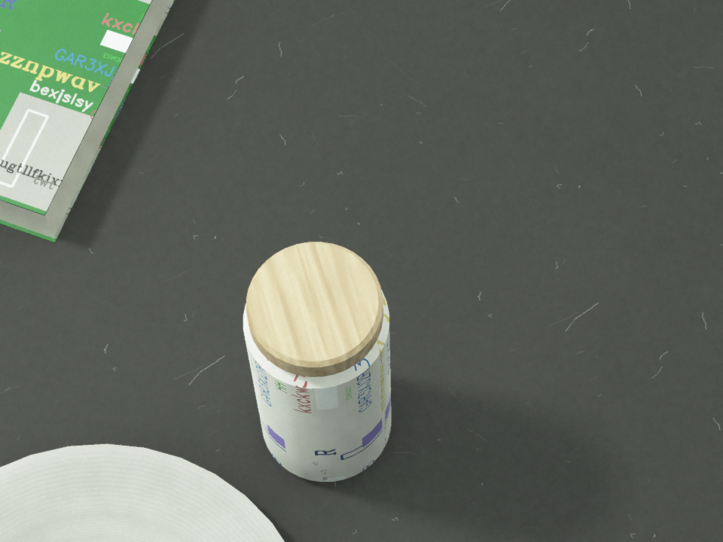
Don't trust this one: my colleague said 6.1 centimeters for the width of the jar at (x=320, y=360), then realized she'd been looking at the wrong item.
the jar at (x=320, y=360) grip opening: 6.2 centimeters
